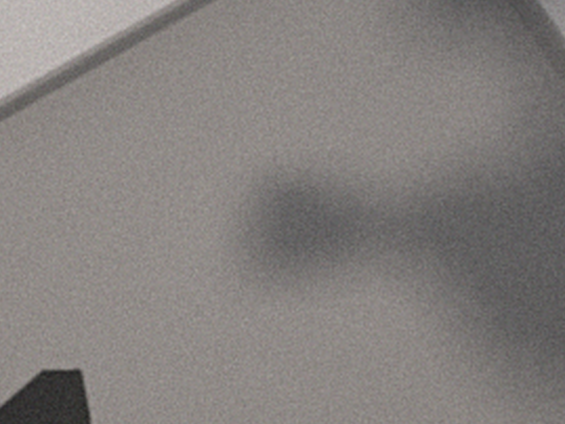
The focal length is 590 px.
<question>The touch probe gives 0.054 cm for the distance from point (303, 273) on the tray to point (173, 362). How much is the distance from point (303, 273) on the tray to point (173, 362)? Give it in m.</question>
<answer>I think there's been a mix-up: it looks like 0.054 m, not 0.054 cm.</answer>
